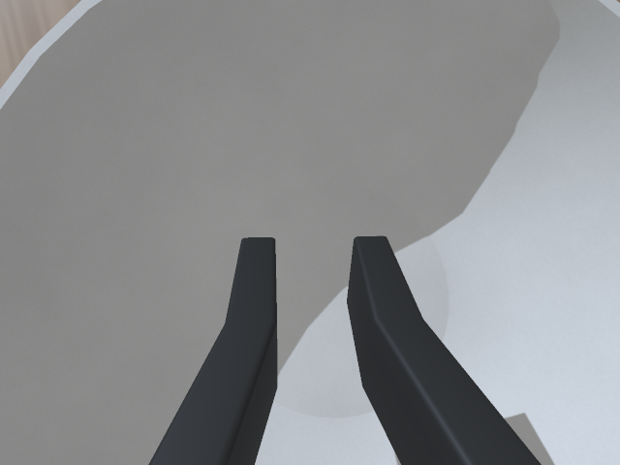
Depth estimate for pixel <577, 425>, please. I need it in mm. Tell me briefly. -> Somewhere near 144 millimetres.
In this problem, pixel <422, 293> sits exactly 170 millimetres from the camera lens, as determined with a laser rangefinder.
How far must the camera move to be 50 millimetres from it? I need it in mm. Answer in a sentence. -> That comes to 120 millimetres.
